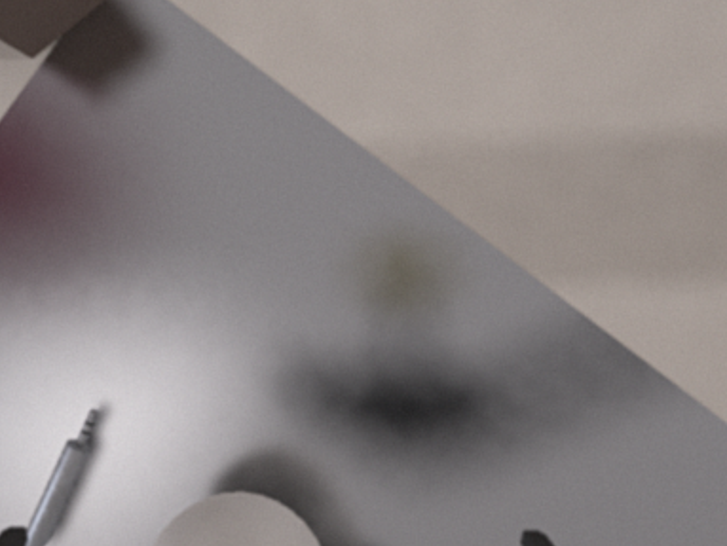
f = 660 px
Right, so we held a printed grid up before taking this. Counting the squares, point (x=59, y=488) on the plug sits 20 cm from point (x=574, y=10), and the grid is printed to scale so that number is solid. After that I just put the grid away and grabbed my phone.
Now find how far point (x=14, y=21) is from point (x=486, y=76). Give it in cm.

Point (x=486, y=76) and point (x=14, y=21) are 13.5 cm apart.

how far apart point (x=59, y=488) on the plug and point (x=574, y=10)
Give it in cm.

The vector from point (x=59, y=488) on the plug to point (x=574, y=10) has a length of 20 cm.

